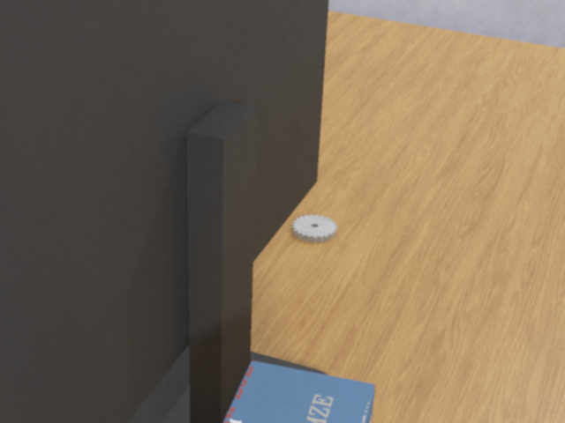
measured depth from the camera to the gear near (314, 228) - 102.7 centimeters
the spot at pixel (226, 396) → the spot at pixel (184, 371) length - 12.1 centimeters
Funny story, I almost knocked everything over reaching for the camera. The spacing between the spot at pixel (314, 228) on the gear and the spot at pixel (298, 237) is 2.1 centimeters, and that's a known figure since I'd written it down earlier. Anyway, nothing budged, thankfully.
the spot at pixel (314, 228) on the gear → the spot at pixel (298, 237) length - 2.1 centimeters
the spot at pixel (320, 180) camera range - 114.5 centimeters
